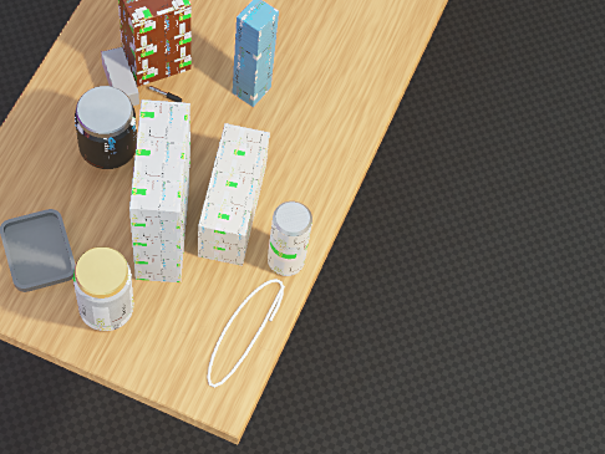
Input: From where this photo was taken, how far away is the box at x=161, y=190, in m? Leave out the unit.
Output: 1.64
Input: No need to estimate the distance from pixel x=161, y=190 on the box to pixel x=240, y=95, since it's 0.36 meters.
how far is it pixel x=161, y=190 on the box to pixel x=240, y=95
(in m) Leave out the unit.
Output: 0.36
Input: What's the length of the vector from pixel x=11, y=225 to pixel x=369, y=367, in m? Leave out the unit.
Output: 0.85
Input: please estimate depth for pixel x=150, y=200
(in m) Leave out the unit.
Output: 1.64
